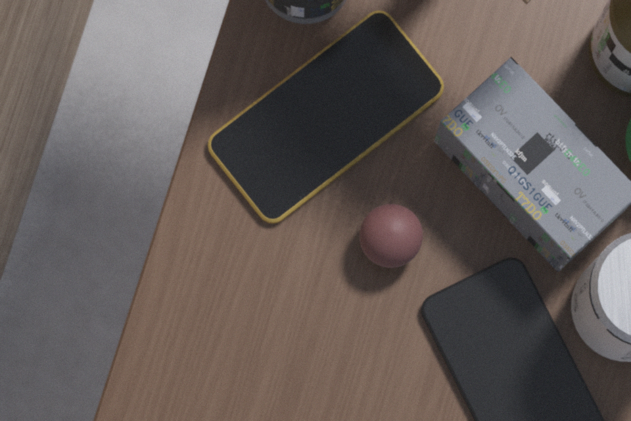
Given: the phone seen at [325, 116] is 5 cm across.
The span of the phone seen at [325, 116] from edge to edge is 5 cm.
